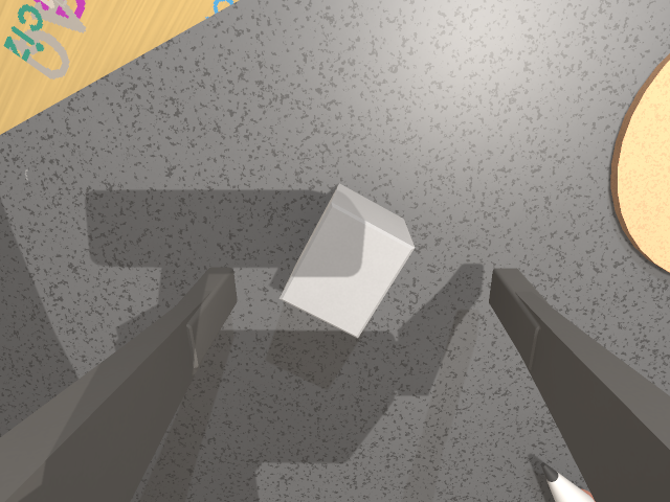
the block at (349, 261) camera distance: 11.9 cm
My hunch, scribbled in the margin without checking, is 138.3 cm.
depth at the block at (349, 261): 11.9 cm
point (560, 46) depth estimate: 13 cm
